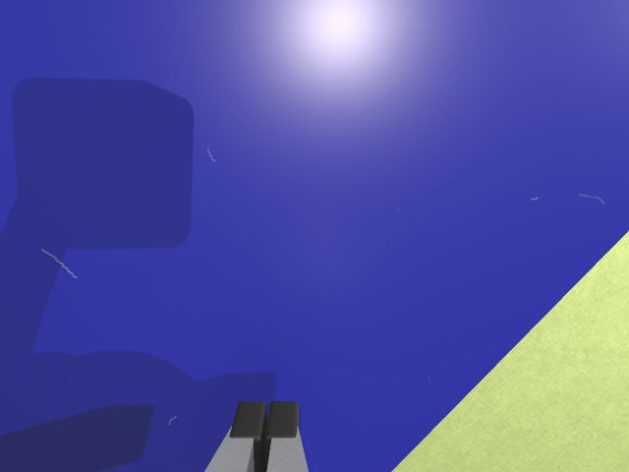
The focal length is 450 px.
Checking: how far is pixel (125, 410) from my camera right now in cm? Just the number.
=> 14.3
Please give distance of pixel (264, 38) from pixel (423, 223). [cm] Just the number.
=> 6.9
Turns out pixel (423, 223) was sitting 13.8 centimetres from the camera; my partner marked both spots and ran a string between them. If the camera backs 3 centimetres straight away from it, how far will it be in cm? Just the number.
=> 16.8
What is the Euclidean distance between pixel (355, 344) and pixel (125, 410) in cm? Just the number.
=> 7.6
